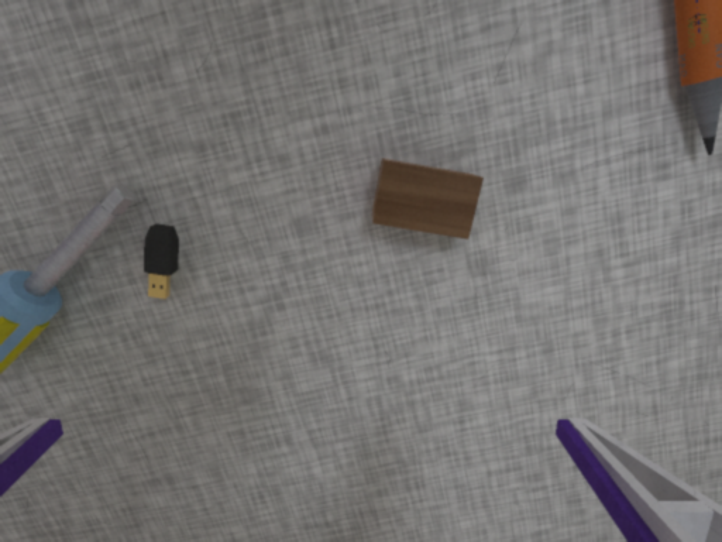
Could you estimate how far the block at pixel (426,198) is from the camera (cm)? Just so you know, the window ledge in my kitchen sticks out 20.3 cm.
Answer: about 18 cm
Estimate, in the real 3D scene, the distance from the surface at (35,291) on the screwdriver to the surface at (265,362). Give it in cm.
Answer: about 10.6 cm
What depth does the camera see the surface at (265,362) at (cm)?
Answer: about 22.3 cm
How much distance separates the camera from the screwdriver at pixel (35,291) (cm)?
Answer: about 19.2 cm
